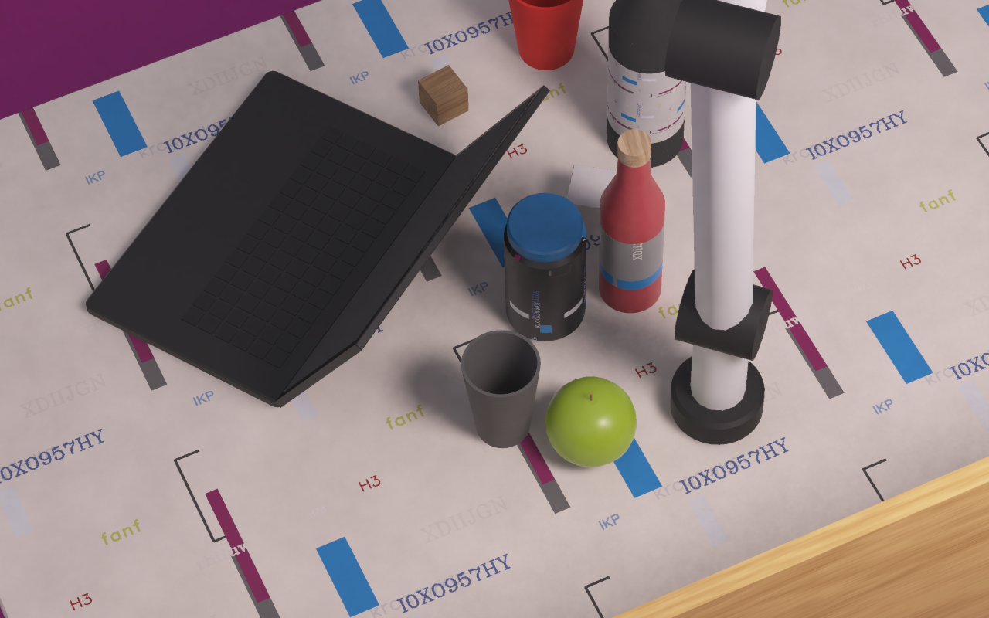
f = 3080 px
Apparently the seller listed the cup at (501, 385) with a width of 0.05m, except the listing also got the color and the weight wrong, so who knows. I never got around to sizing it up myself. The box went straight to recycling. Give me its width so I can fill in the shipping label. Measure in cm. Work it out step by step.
Distance from the camera ≈ 277.0 cm
Endpoints: (468, 396), (538, 380)
Apparent size = sqrt((538 - 468)^2 + (396 - 380)^2) = 72 px
Real size = distance from the camera * apparent size / focal length = 277.0 * 72 / 3080 = 6.5 cm
